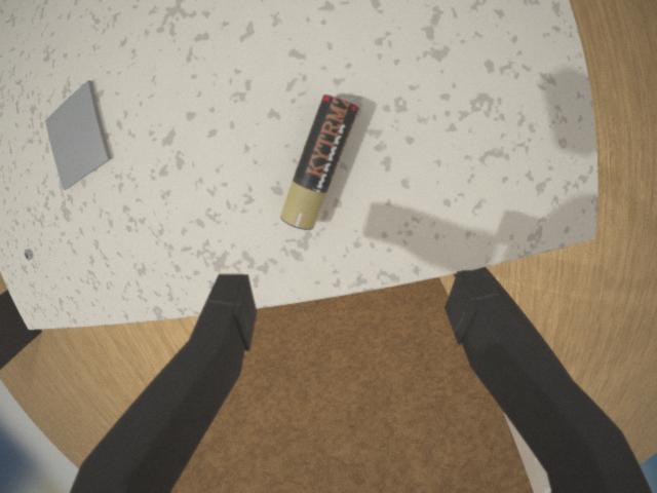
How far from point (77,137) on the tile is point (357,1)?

19.6 centimeters.

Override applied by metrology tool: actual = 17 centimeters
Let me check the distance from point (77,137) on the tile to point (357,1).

17 centimeters.

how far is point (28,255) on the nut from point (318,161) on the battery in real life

25.5 centimeters.

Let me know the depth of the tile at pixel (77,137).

12.9 centimeters.

